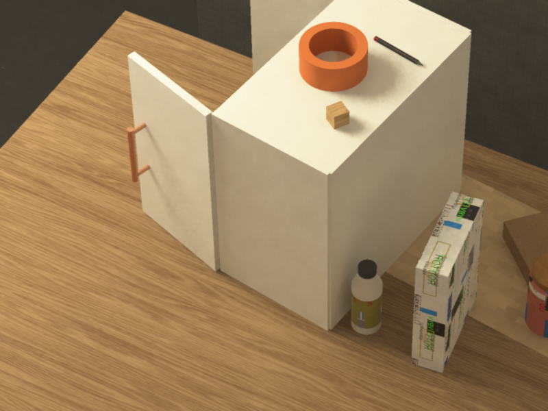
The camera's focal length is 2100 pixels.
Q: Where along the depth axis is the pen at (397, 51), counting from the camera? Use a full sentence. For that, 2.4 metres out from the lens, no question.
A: The pen at (397, 51) is at a depth of 2.4 metres.
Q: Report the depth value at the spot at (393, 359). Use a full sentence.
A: The spot at (393, 359) sits 2.44 metres from the camera.
